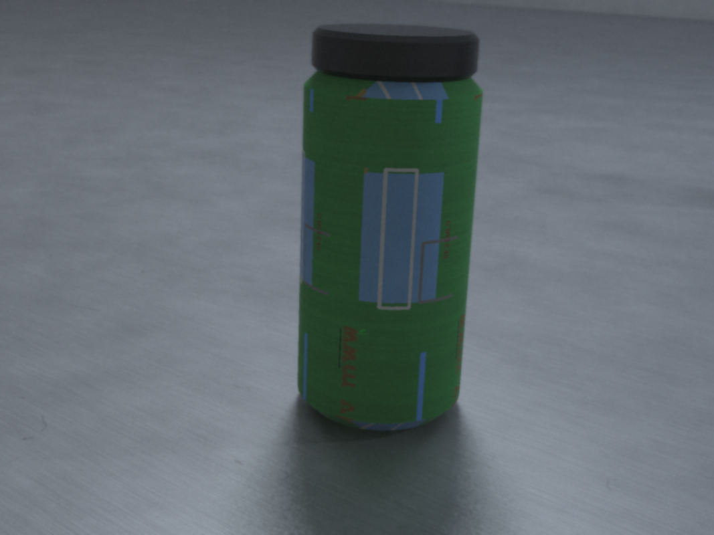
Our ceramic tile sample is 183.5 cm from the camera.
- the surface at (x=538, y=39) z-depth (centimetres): 222.6
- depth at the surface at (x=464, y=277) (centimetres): 35.3
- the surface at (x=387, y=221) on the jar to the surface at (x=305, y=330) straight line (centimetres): 5.9
